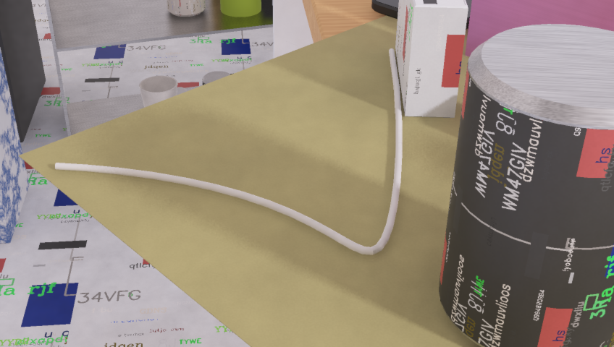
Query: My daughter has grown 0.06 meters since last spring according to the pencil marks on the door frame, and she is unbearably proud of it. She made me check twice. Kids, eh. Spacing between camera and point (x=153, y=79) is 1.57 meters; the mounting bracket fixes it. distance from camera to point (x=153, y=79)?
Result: 1.57 meters
